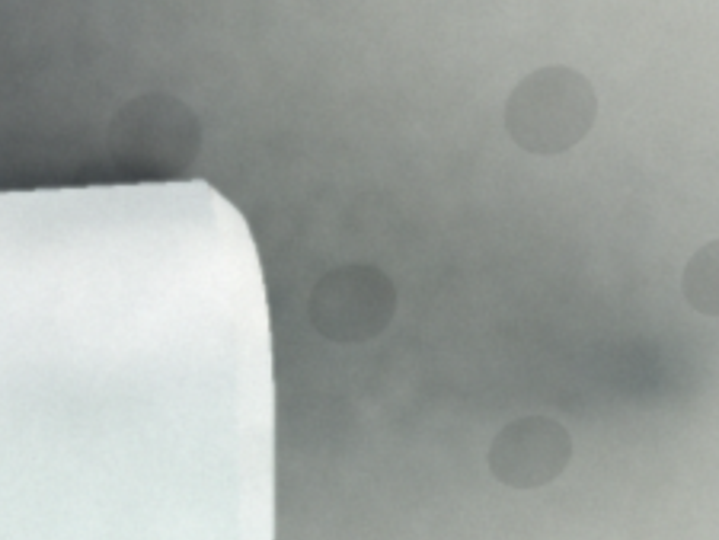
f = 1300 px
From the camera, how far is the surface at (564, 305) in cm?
~10.9 cm
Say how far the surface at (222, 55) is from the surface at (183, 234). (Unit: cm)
~1.8 cm
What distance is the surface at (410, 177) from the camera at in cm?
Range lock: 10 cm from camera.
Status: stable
10 cm
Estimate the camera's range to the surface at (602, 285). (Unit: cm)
~10.7 cm
